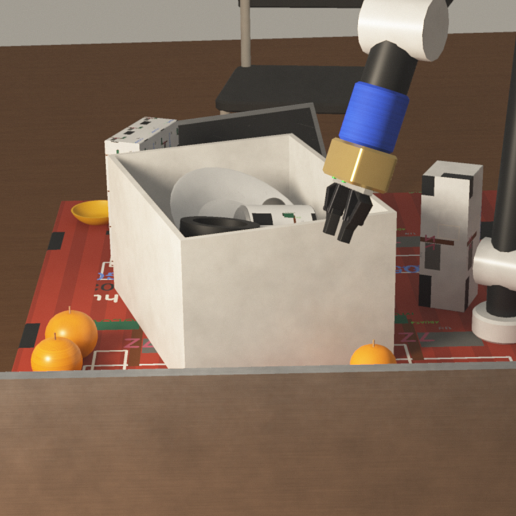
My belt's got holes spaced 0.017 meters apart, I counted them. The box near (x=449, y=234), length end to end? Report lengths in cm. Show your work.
Distance ≈ 216.5 cm
Edges: (446, 309), (453, 162)
Size in the image = √((453 − 446)² + (309 − 162)²) = 147 px
Focal length ≈ 1460 px
Physical size = distance × size in the image / focal length = 216.5 × 147 / 1460 = 21.8 cm
